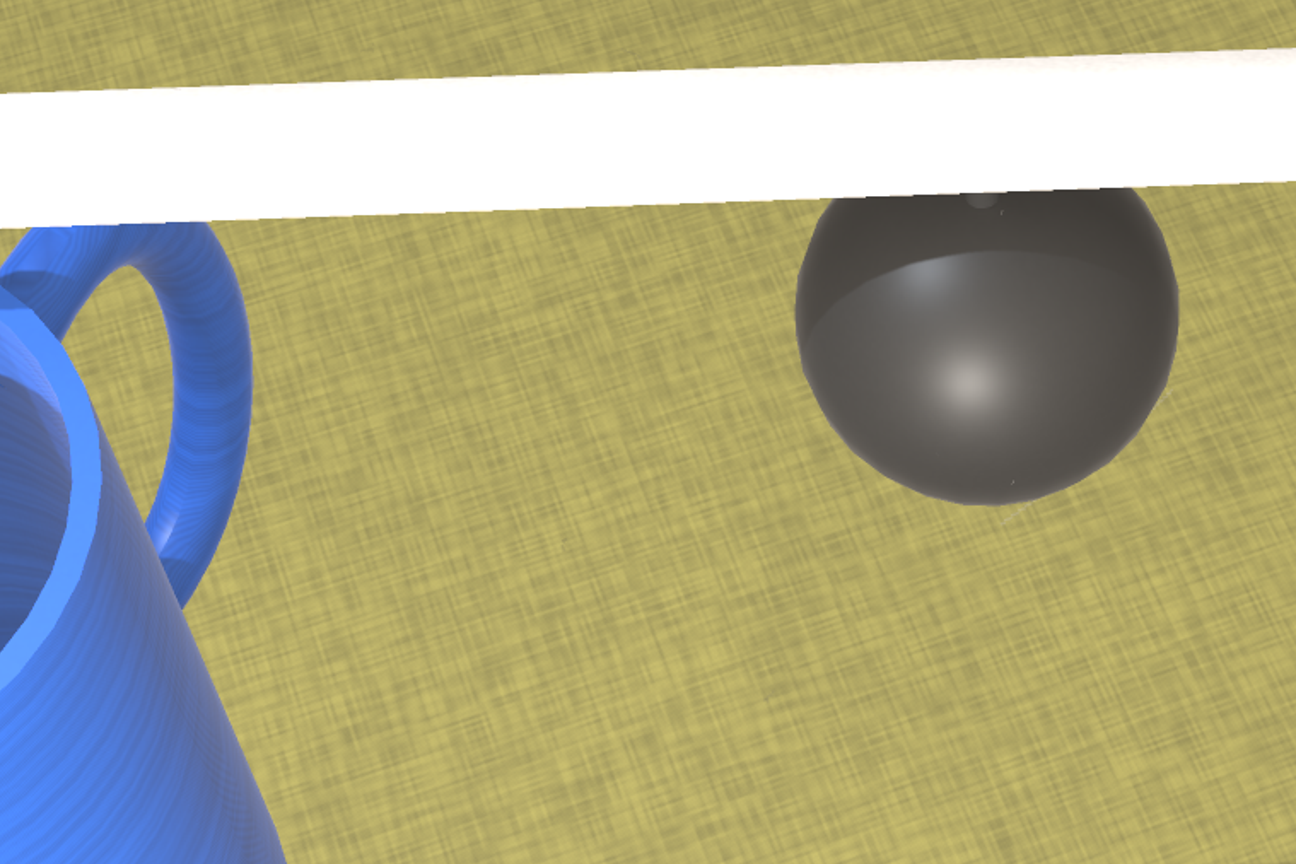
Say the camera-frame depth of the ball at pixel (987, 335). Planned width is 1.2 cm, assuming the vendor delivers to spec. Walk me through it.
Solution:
Real size: about 4.1 cm
Opposite edges: (799, 356), (1175, 342)
Size in the image = sqrt((1175 - 799)^2 + (356 - 342)^2) = 376 px
Focal length: about 3580 px
Depth = focal length * real size / size in the image = 3580 * 4.1 / 376 = 39.0 cm
